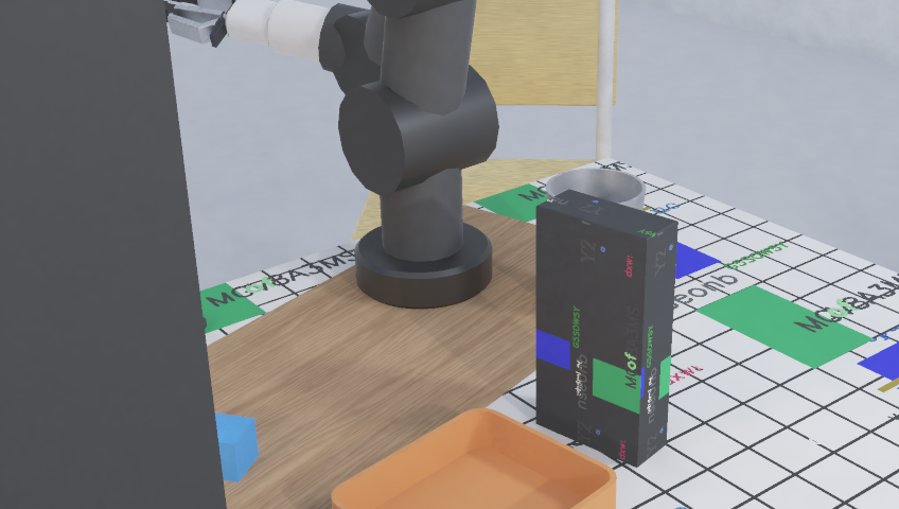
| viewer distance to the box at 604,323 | 34.4 in. |
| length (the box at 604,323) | 7.1 in. |
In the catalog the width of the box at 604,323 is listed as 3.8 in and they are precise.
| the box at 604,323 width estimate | 3.8 in. |
